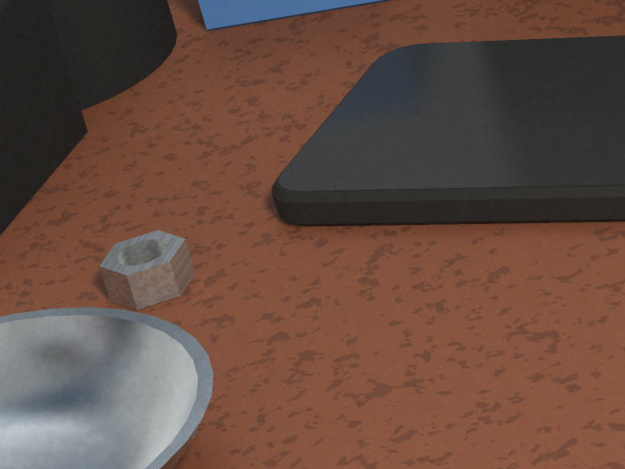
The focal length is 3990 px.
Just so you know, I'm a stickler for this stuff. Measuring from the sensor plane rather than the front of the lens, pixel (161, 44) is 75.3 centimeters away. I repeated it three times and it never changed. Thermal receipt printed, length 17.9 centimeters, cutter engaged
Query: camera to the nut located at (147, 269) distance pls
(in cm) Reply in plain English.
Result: It's 66.2 centimeters away.
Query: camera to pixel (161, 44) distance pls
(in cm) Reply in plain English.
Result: That's 75.3 centimeters.
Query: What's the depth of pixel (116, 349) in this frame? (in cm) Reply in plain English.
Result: 63.1 centimeters.
